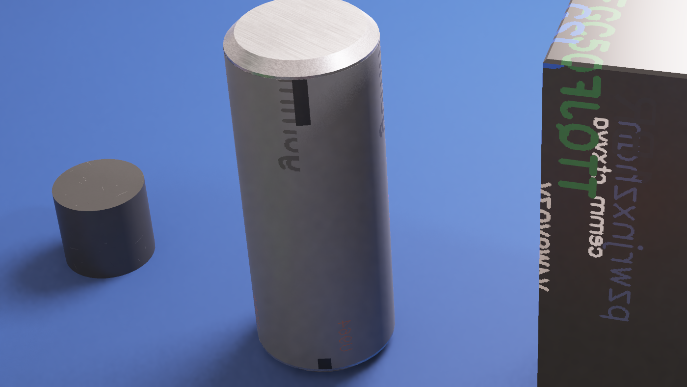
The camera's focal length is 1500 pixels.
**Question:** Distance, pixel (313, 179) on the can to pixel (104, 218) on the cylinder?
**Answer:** Roughly 0.128 meters.

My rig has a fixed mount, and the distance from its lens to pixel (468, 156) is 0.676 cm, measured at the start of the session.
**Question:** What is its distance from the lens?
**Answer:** Roughly 0.676 meters. The 0.676 cm figure must have the wrong number or unit.

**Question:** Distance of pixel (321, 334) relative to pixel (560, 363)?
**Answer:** ~0.154 meters

